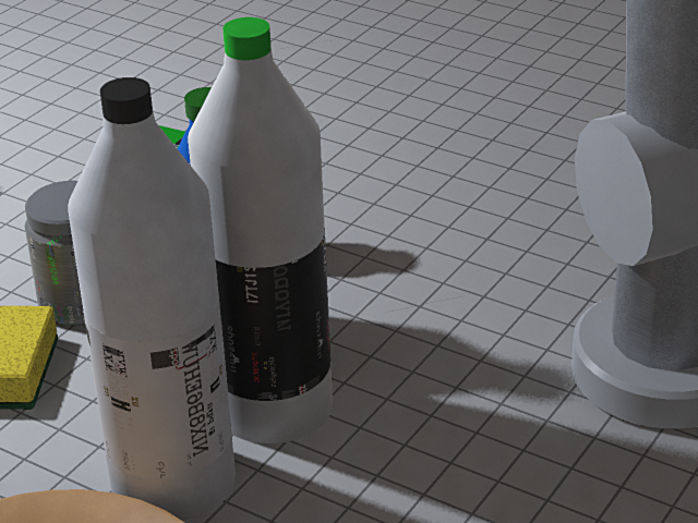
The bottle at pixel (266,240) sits 1046 millimetres from the camera.
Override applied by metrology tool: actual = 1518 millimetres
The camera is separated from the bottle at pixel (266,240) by 1518 millimetres.
